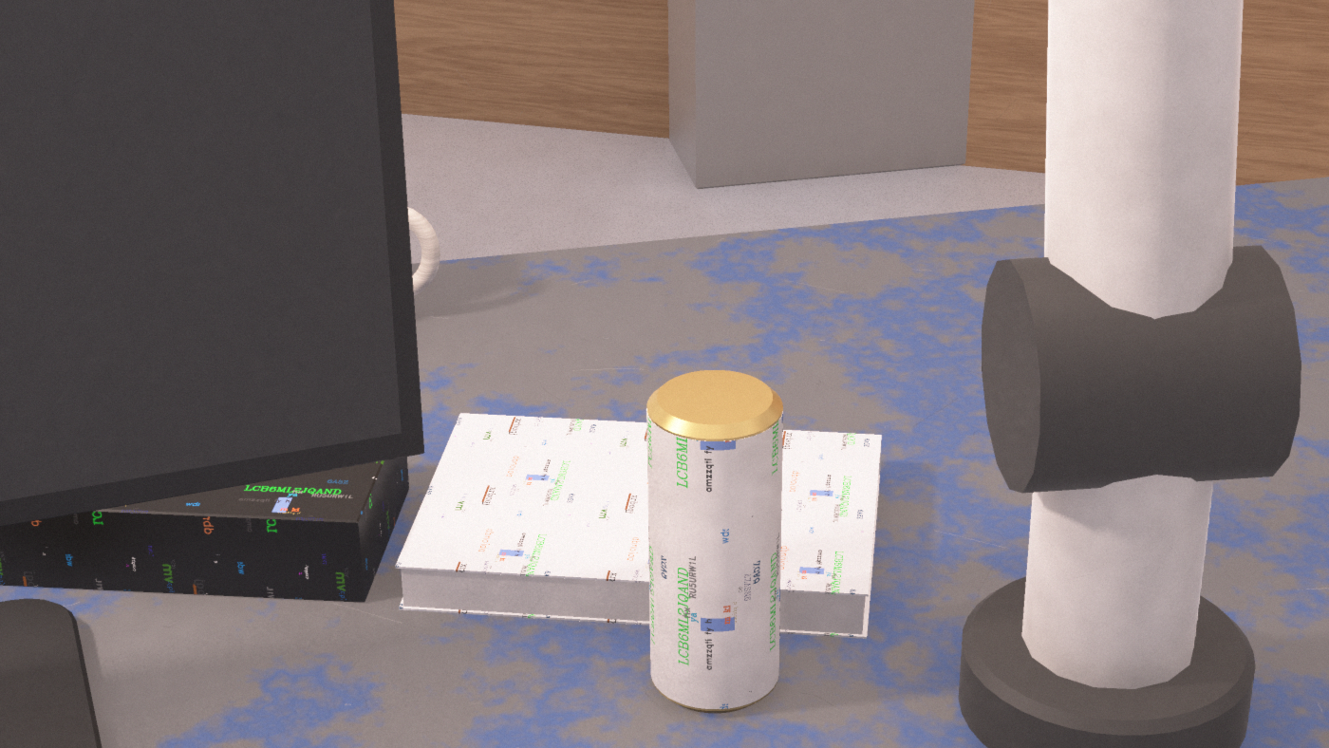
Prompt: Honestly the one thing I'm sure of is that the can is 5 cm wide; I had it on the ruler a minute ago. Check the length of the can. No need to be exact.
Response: It's 13 cm long.

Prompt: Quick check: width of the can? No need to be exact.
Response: The answer is 5 cm.

